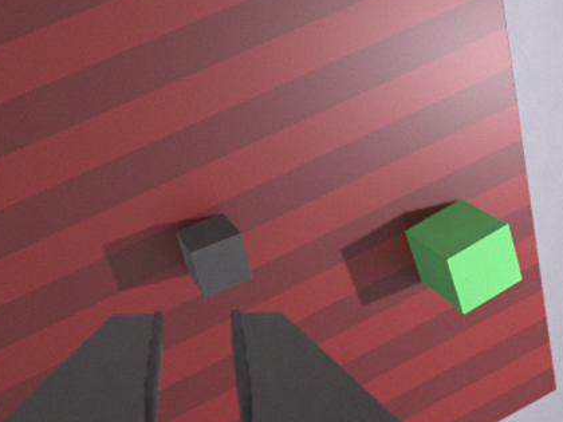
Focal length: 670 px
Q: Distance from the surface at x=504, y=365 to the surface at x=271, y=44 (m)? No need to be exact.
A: 0.34
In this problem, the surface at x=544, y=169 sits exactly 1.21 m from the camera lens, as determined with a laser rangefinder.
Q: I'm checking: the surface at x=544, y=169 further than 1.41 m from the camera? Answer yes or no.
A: No
